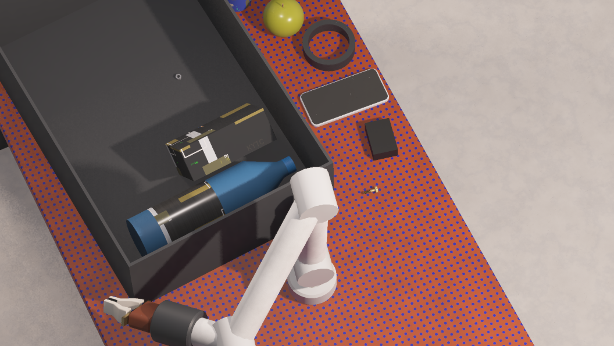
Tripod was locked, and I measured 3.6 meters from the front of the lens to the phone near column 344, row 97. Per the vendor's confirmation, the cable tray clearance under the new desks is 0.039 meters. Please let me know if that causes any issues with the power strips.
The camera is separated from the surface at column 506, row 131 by 4.11 meters.
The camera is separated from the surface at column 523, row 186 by 4.07 meters.
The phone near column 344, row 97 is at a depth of 3.6 meters.
